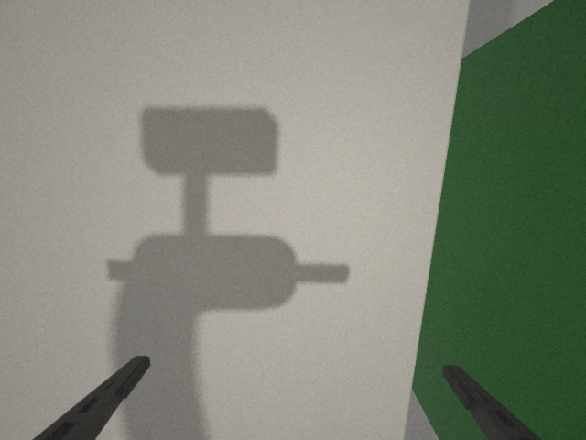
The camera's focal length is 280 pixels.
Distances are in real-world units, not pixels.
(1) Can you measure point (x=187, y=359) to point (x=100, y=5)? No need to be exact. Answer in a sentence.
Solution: The vector from point (x=187, y=359) to point (x=100, y=5) has a length of 24 cm.
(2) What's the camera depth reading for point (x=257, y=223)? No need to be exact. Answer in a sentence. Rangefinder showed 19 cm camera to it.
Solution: The camera sees point (x=257, y=223) at a depth of 19 cm.
